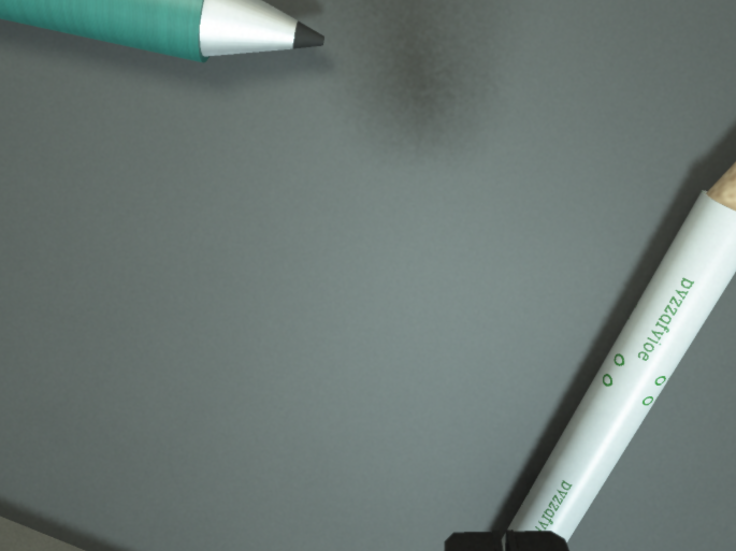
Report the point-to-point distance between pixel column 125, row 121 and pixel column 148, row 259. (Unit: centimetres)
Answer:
3
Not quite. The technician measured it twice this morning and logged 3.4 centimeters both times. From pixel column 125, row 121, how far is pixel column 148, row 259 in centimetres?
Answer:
3.4
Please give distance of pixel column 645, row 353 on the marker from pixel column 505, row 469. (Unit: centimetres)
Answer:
5.4
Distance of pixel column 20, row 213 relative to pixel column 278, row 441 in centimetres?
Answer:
8.8
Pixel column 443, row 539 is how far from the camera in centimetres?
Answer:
21.7
